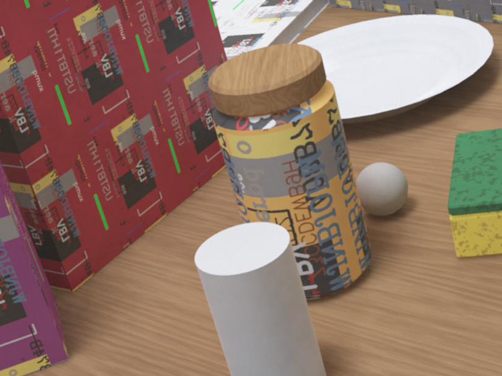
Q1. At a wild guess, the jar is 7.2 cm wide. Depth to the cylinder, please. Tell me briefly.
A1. The cylinder sits about 48.4 cm away.

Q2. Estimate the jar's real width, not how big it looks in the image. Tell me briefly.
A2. It's about 6.3 cm across.

